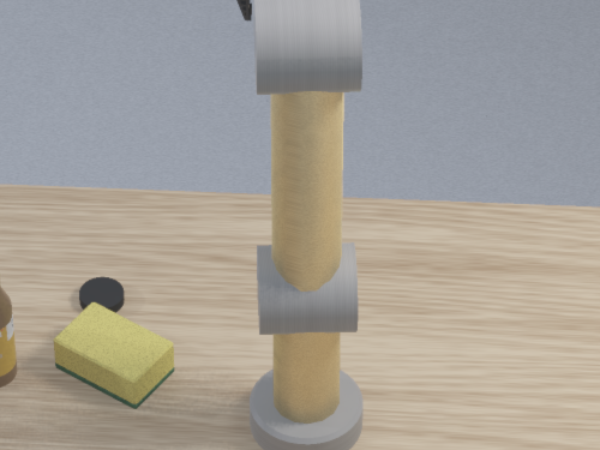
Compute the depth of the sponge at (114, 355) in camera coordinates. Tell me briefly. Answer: Relative to the camera, the sponge at (114, 355) sits at a depth of 2.87 m.
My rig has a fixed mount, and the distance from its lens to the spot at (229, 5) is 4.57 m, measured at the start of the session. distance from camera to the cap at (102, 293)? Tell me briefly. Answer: Along the camera's viewing axis, the cap at (102, 293) is 2.97 m out.
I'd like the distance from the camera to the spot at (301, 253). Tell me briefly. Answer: The z-distance from the camera to the spot at (301, 253) is 2.67 m.
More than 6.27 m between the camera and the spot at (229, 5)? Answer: nope
